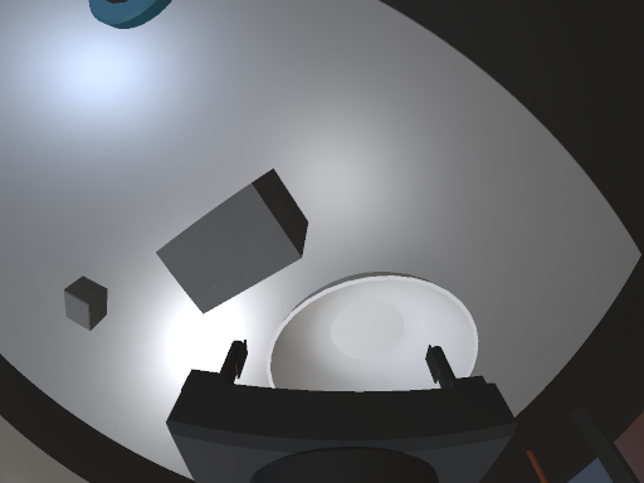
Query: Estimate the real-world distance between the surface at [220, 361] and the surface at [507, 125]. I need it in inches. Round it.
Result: 13
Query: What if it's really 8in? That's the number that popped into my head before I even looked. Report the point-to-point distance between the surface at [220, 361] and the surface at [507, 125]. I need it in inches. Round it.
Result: 13
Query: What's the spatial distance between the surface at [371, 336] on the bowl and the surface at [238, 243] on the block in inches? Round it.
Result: 6
